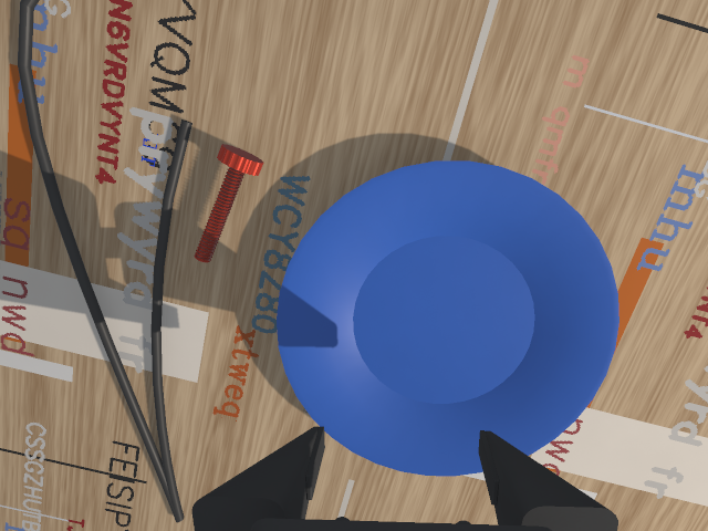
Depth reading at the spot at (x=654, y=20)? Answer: 17.7 cm
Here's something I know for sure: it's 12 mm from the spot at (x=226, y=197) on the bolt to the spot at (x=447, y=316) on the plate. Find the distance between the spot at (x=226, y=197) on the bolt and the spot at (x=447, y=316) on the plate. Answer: About 12.1 cm, going by the photo. Is 12 mm a typo?
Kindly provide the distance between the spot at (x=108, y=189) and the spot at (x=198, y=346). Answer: 9 cm
